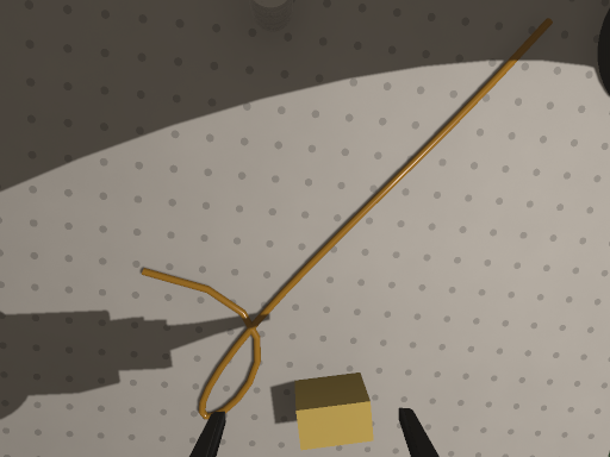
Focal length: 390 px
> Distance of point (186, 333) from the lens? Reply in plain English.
I'd say 253 millimetres.
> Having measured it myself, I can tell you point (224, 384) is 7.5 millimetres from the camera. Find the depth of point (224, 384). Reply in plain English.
It looks closer to 261 millimetres, so I'd double-check that 7.5 millimetres.
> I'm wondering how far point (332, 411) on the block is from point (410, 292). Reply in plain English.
Looks like 88 millimetres.
